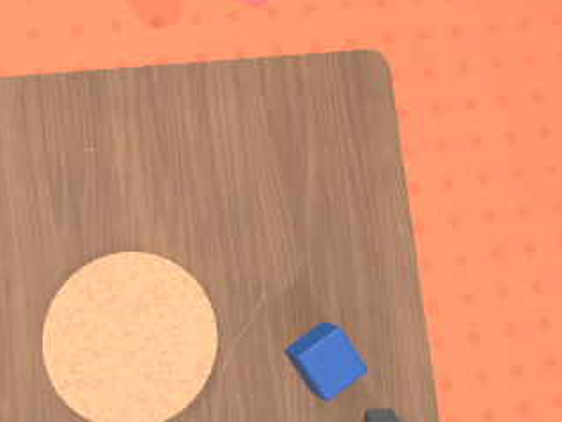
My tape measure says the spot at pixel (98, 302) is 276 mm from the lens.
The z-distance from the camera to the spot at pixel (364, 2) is 319 mm.
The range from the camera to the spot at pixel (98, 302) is 276 mm.
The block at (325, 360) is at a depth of 282 mm.
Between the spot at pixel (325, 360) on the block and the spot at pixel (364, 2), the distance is 161 mm.
